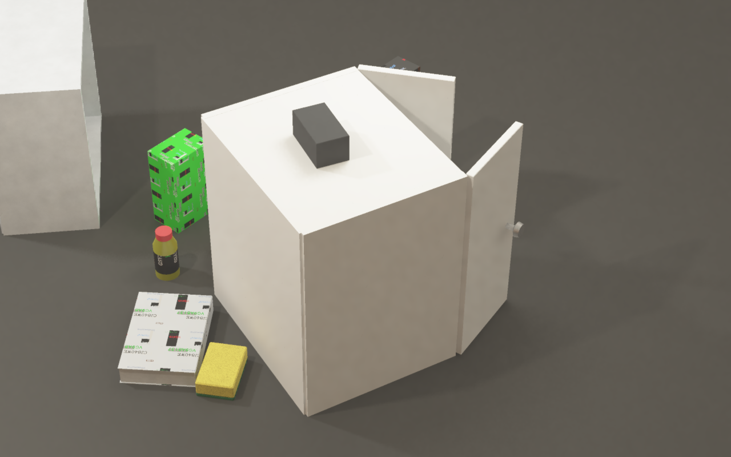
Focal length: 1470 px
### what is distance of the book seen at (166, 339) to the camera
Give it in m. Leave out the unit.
2.53

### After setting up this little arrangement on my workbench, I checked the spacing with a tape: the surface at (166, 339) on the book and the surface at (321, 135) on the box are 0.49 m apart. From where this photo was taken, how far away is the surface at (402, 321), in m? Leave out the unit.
2.43

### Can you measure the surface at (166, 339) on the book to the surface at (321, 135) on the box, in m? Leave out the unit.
0.49

